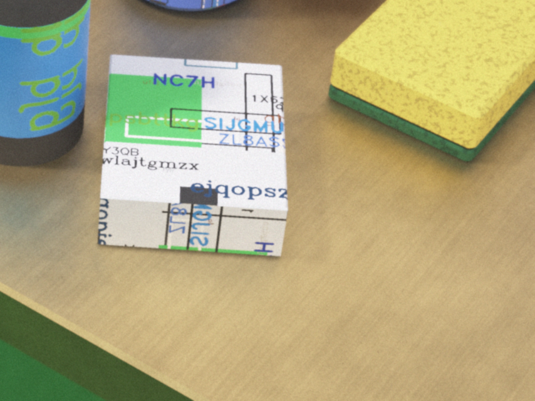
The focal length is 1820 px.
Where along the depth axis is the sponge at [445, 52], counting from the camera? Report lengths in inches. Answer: 29.2 in
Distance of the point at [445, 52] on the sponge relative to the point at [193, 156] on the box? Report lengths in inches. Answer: 4.9 in
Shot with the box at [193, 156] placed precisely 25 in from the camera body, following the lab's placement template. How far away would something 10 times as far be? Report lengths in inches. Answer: 250 in
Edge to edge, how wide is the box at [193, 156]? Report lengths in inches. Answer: 2.5 in
